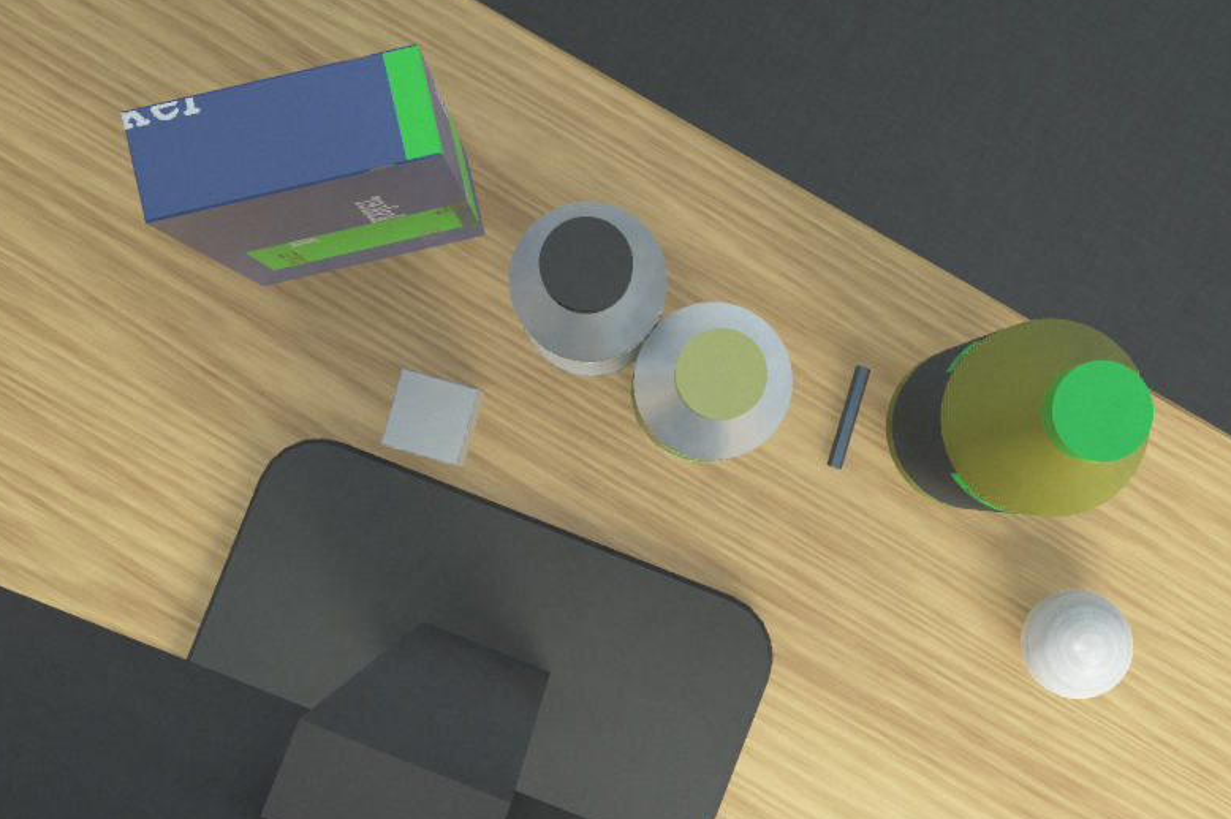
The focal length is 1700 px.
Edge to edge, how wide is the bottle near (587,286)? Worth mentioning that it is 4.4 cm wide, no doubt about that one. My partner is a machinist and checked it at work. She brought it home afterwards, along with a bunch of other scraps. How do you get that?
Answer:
Actual span ≈ 4.4 cm (your figure)
So the width is 4.4 cm.
